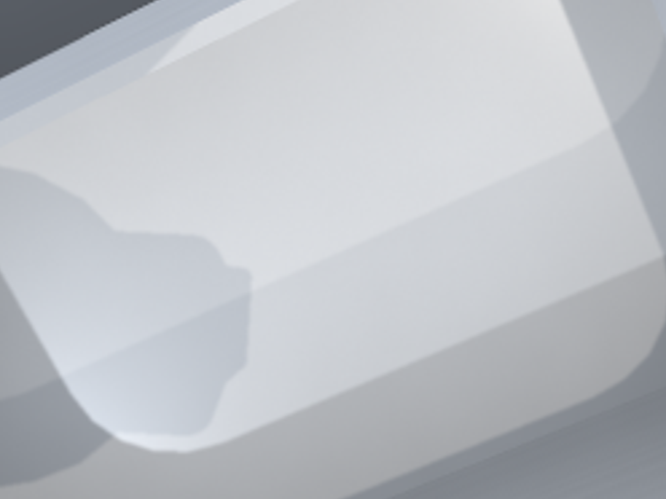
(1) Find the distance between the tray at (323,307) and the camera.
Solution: 236 millimetres
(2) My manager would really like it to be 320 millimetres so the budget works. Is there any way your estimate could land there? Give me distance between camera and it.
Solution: 236 millimetres
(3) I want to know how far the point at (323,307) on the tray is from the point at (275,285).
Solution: 9 millimetres
